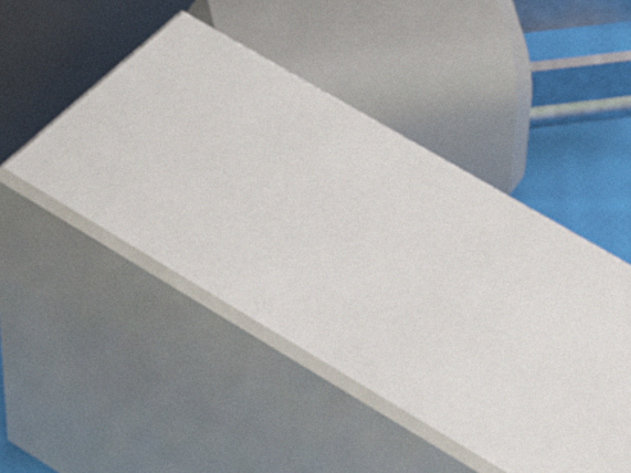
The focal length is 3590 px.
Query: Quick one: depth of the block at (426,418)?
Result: 14.2 inches.
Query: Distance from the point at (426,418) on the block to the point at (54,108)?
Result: 3.9 inches.
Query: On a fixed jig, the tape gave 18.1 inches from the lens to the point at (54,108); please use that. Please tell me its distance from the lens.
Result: 18.1 inches.
